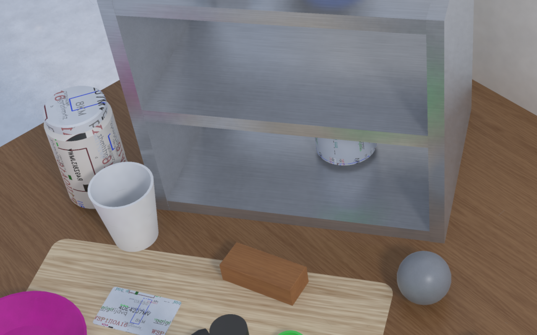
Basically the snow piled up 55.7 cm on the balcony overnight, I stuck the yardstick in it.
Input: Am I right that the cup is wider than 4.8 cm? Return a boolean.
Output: True
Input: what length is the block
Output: About 9.5 cm
